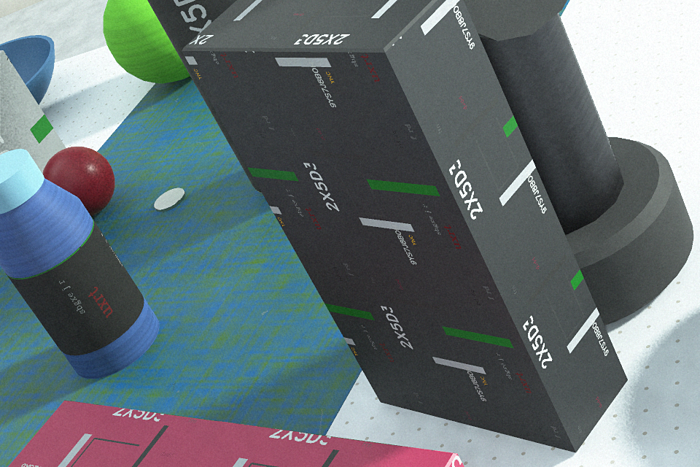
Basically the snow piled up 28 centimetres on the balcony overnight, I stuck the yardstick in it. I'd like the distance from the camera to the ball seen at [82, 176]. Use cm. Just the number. 75
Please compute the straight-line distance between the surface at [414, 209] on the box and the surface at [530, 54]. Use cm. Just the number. 8
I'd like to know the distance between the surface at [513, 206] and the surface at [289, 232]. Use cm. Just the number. 9.2
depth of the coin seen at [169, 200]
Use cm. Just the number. 74.6
